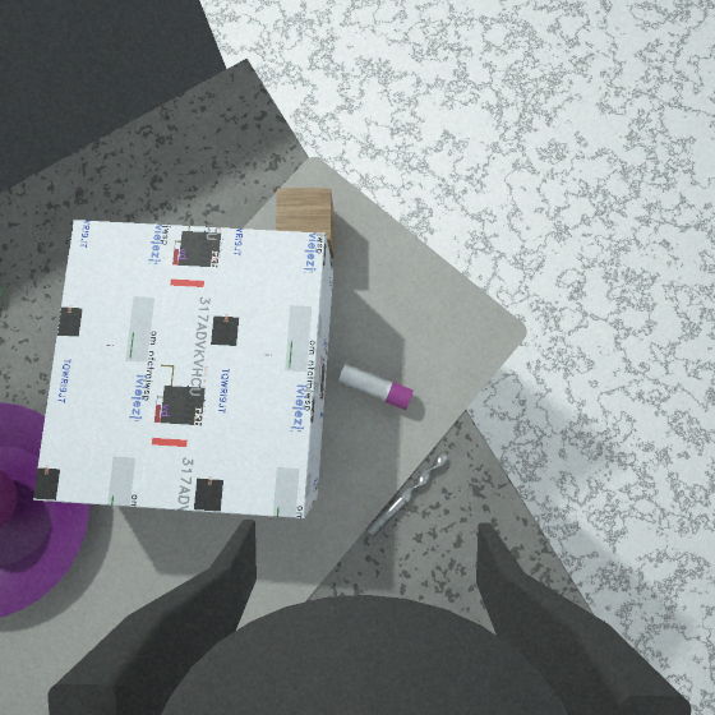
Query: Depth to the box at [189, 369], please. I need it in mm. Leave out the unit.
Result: 374
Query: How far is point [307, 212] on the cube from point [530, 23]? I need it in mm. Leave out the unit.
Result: 1545
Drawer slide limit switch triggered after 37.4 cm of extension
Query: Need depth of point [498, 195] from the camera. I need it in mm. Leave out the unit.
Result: 1449
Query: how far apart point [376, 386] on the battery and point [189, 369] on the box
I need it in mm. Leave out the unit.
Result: 167
